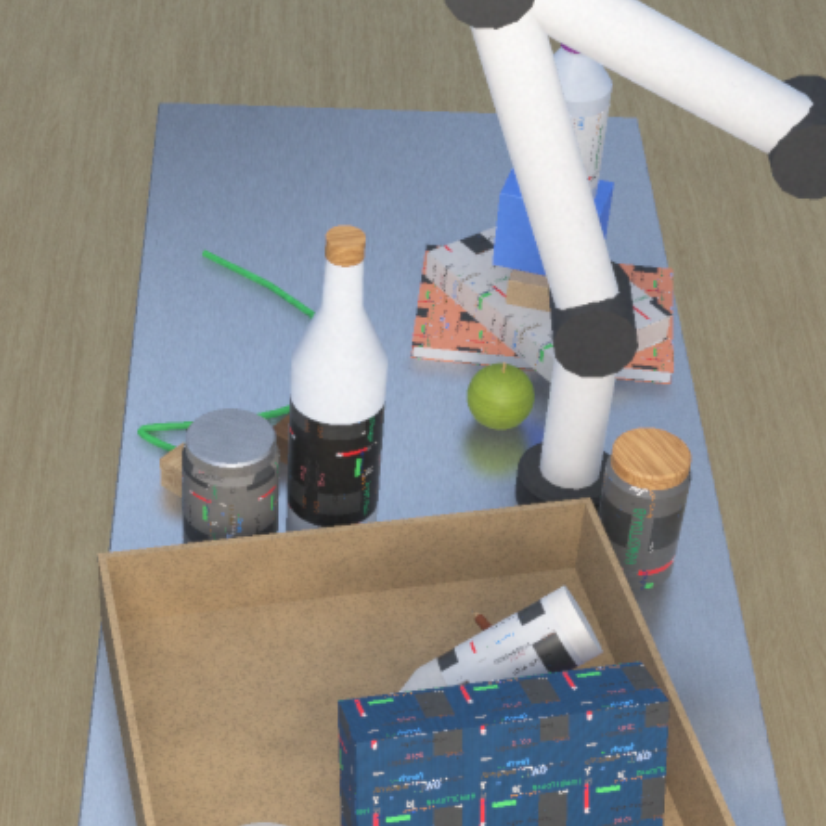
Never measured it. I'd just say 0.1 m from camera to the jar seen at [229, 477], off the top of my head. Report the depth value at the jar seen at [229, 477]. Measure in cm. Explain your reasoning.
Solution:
Actual size ≈ 7.6 cm
Endpoints: (182, 476), (279, 476)
Apparent size = 279 − 182 = 97 px
Focal length ≈ 2080 px
Depth = focal length × actual size ÷ apparent size = 2080 × 7.6 ÷ 97 = 163.0 cm
